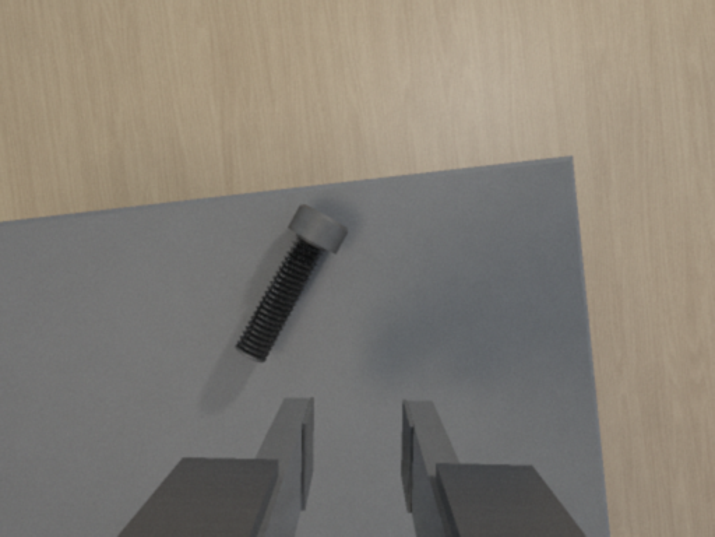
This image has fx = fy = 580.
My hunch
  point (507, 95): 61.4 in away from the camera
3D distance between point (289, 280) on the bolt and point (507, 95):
37.9 in
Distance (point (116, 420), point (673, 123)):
44.3 in
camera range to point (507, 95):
41.3 in
